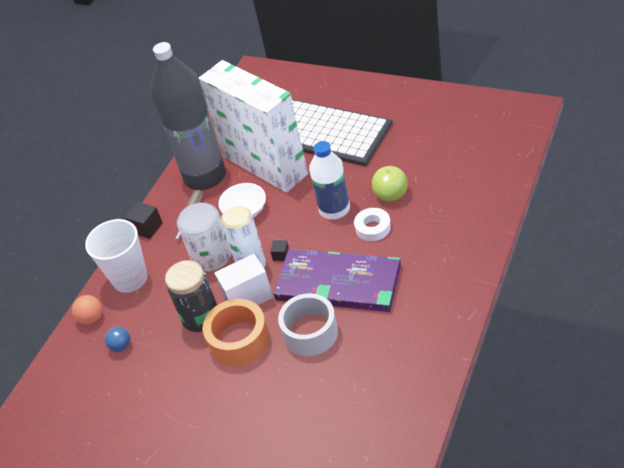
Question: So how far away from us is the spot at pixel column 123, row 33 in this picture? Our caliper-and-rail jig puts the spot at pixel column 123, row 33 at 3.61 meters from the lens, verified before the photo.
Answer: 3.61 meters.

